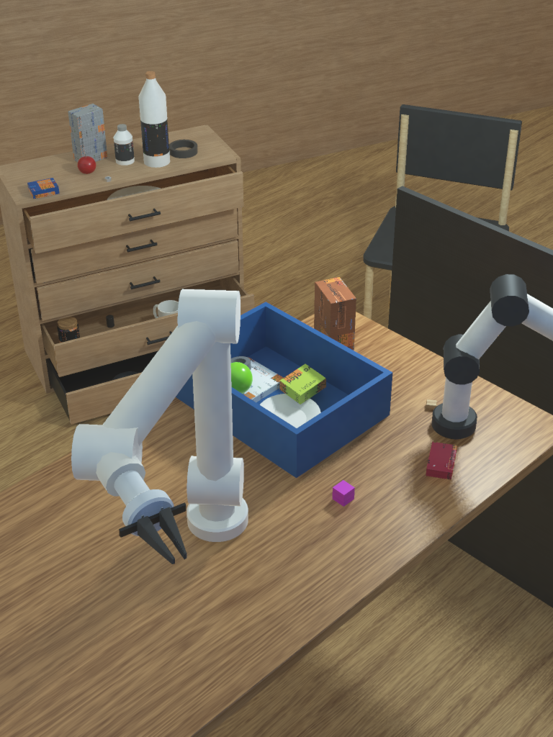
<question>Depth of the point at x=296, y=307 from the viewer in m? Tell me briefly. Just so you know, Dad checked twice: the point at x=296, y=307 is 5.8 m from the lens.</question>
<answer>The depth of the point at x=296, y=307 is 5.8 m.</answer>
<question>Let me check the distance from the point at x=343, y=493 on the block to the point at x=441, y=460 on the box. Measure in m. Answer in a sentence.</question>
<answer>The distance from the point at x=343, y=493 on the block to the point at x=441, y=460 on the box is 0.31 m.</answer>
